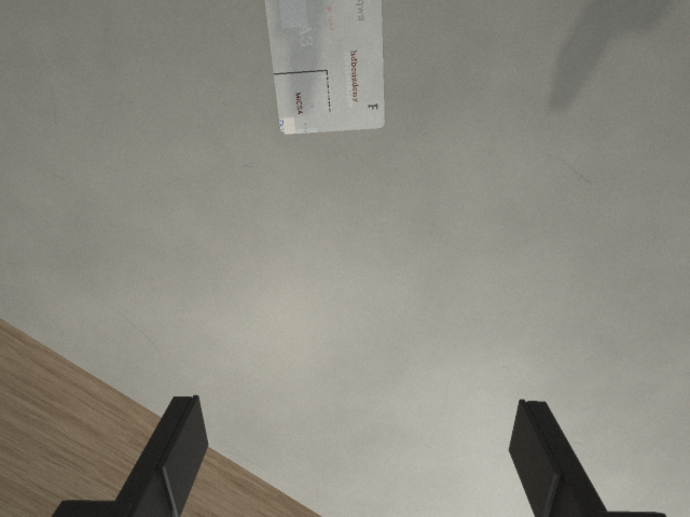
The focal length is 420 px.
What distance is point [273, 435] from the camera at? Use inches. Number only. 11.9
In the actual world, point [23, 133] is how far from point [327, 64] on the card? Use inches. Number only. 6.5
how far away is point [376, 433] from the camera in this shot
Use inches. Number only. 11.8
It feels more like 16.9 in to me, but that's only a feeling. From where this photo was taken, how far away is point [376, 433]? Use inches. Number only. 11.8
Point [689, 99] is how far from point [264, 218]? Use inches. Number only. 8.8
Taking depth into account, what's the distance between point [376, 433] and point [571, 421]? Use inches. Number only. 5.3
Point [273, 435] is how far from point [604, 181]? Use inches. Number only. 10.5
